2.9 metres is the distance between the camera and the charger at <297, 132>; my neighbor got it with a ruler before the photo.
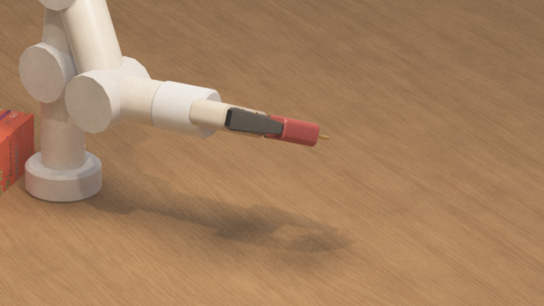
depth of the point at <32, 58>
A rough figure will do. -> 3.1 metres
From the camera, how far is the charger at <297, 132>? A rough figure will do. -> 2.9 metres
